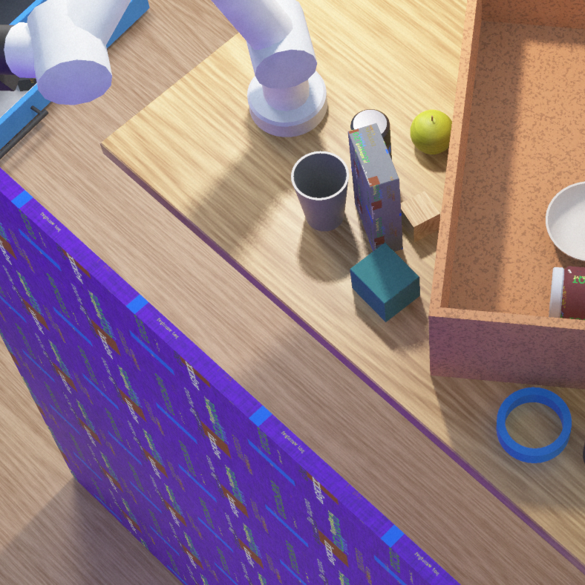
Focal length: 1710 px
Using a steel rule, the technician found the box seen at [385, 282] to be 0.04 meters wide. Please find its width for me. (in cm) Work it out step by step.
Actual span ~ 4.0 cm (as stated)
No estimate is needed, so the answer is 4.0 cm.
